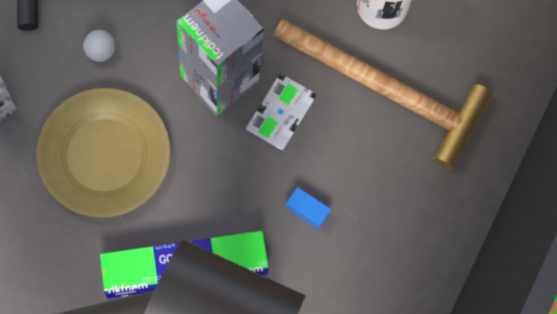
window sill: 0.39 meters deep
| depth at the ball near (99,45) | 1.66 meters |
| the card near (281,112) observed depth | 1.67 meters |
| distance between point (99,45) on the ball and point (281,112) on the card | 0.24 meters |
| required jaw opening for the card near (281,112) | 0.05 meters |
